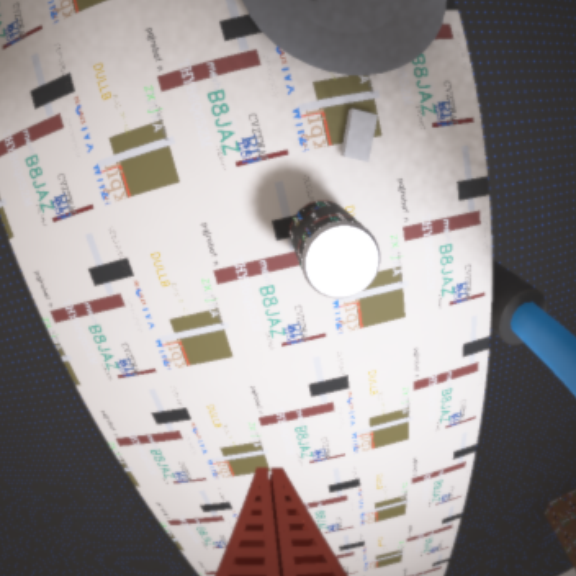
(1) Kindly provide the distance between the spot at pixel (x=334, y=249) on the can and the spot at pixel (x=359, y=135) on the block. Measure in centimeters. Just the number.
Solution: 14.4
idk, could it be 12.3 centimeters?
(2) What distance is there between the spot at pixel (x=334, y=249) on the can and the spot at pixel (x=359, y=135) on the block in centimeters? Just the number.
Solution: 14.4
